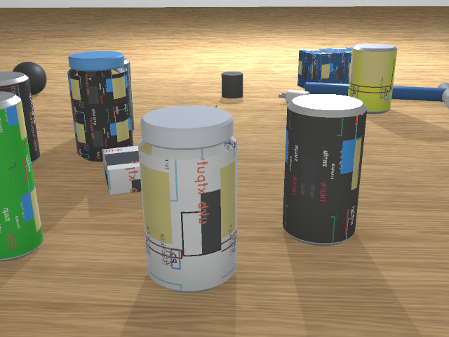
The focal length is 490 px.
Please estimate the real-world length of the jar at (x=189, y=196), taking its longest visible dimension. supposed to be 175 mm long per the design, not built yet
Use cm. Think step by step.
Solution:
Distance ≈ 36.6 cm
Opposite edges: (187, 105), (187, 292)
Size in the image = 292 − 105 = 187 px
Actual size = distance × size in the image ÷ focal length = 36.6 × 187 ÷ 490 = 14.0 cm
